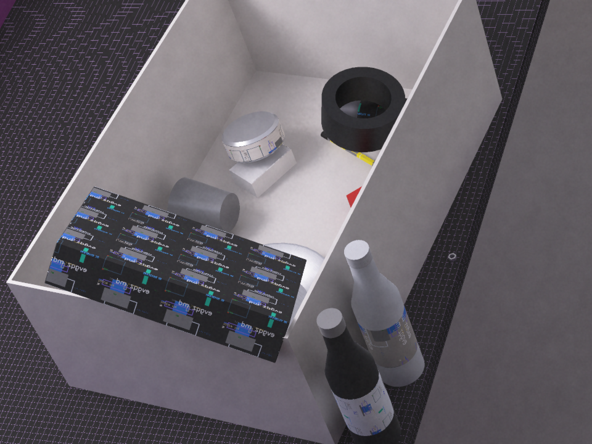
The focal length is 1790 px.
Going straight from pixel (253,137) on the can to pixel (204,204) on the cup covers 12 centimetres.
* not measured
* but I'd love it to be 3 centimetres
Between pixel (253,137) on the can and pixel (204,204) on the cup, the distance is 12 centimetres.
